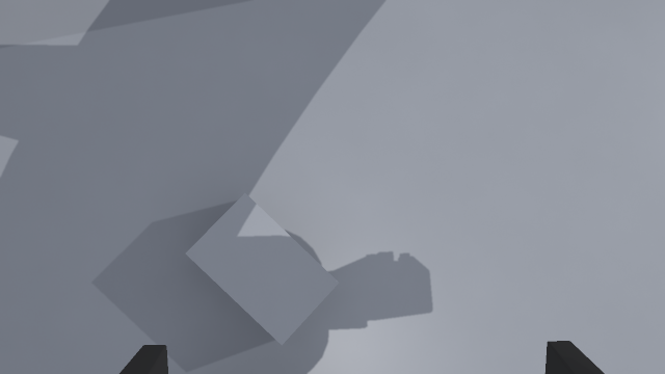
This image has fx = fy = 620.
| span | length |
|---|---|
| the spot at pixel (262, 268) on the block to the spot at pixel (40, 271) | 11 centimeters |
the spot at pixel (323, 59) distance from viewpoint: 33 centimeters
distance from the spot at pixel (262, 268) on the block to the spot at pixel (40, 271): 11 centimeters
